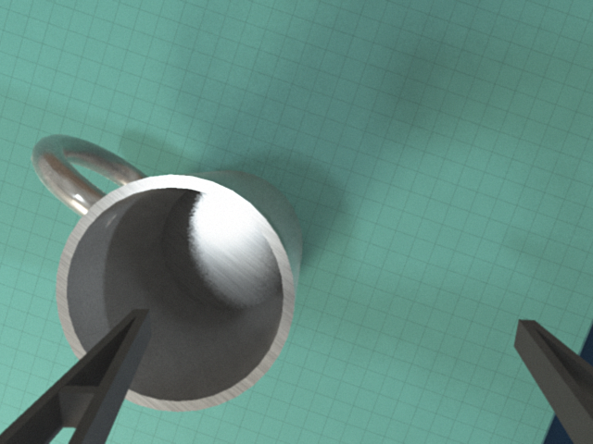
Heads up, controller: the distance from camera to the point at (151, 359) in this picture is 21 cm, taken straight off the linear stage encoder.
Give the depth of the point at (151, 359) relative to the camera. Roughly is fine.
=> 21 cm.
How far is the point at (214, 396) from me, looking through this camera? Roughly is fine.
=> 18 cm.
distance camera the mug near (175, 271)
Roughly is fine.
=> 29 cm.
